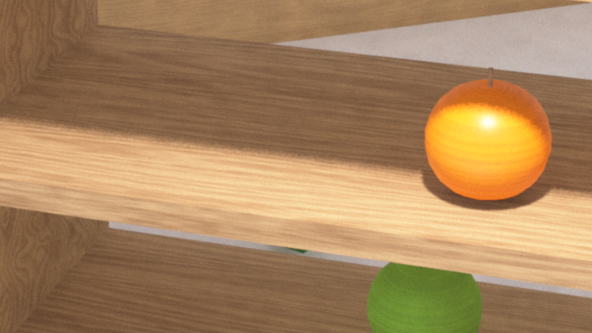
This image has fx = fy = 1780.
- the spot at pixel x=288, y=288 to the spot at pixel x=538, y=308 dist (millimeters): 164
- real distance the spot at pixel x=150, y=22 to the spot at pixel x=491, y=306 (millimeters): 543
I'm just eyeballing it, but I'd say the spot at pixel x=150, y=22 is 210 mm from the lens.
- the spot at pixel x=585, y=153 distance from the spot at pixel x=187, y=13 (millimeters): 653
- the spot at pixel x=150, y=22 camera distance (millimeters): 1580
